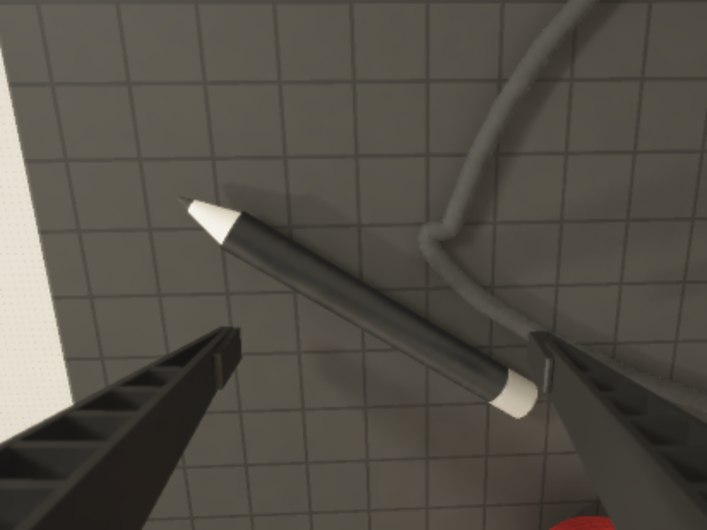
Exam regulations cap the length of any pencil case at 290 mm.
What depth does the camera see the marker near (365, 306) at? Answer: 144 mm
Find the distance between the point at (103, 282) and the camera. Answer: 157 mm
